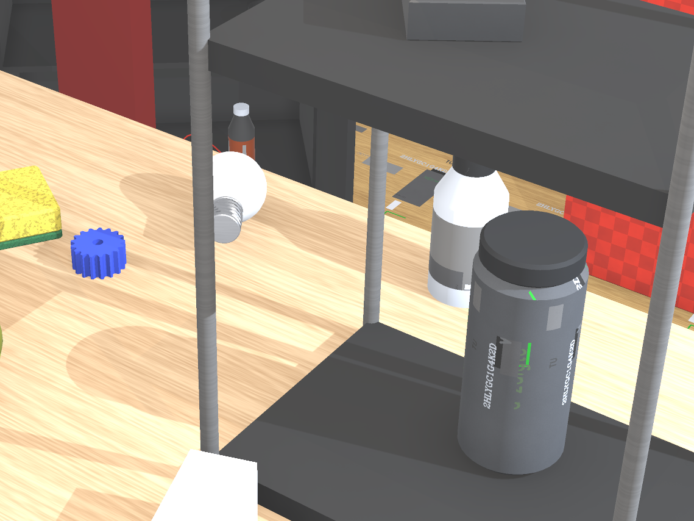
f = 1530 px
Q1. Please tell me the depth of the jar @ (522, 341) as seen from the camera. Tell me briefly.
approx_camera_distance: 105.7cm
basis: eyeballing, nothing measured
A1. About 84.7cm.

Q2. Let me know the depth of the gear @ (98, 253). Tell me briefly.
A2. The depth is 108.8cm.

